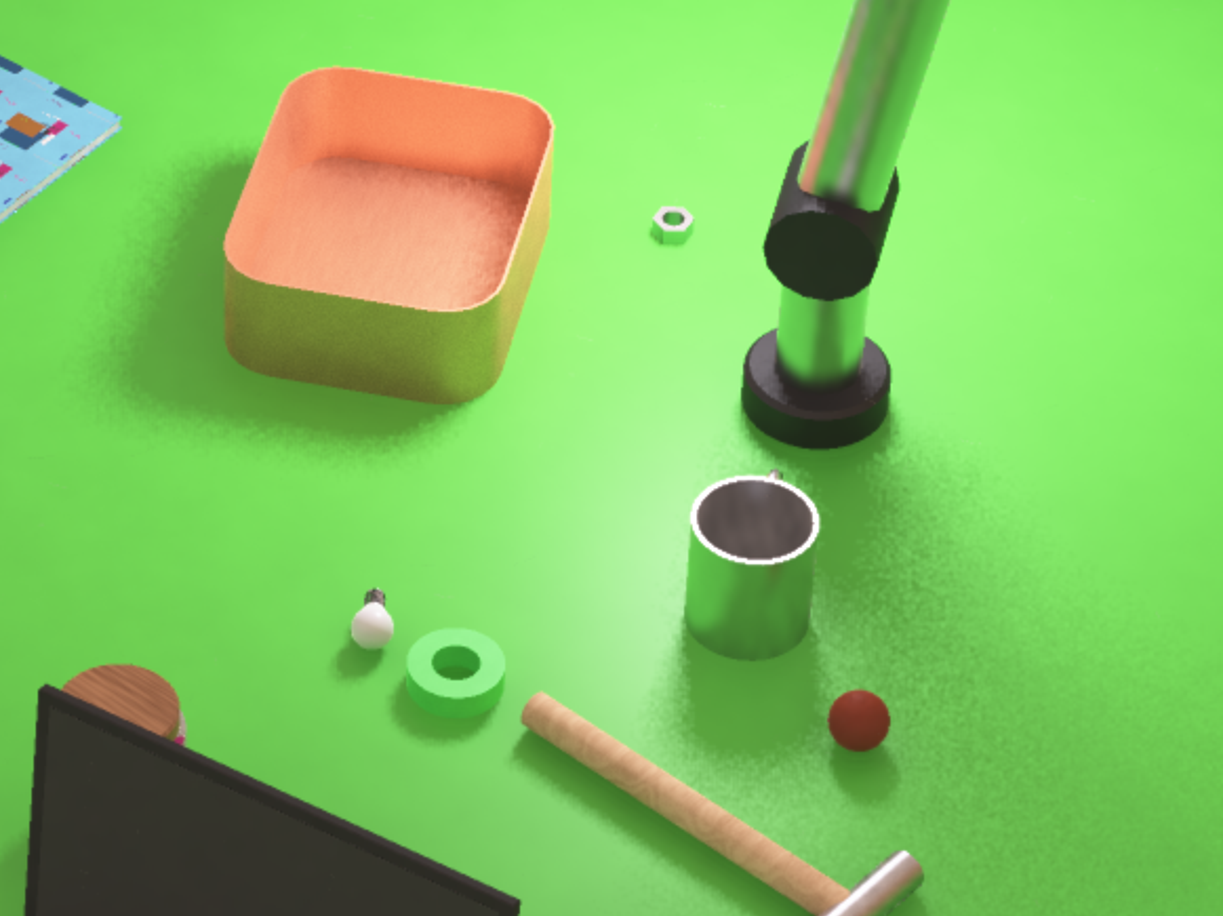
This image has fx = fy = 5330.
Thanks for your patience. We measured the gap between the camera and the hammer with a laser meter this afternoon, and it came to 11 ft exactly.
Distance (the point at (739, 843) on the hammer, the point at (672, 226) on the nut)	2 ft
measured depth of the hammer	11 ft
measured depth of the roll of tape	11 ft
